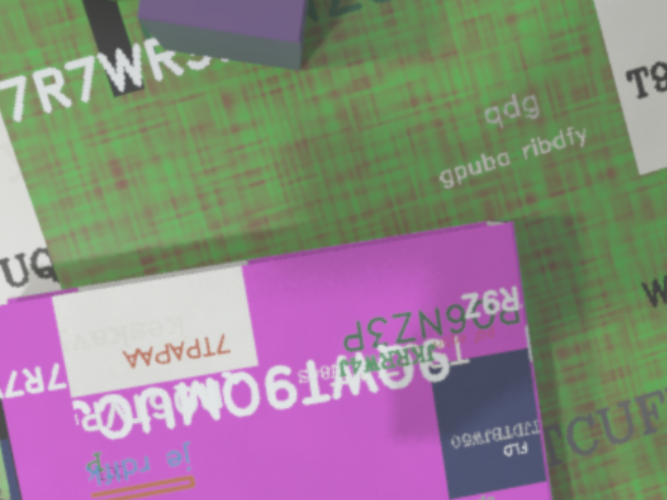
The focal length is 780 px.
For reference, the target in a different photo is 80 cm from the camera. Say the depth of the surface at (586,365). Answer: 23.3 cm
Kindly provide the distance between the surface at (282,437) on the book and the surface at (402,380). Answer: 3.5 cm
